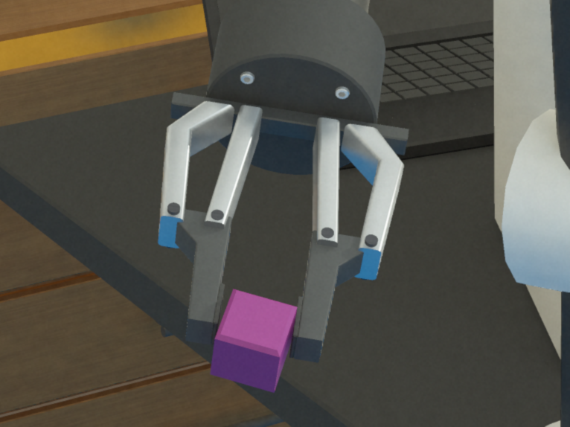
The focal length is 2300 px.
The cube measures 2.4 cm across.
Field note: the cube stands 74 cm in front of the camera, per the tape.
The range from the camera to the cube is 74 cm.
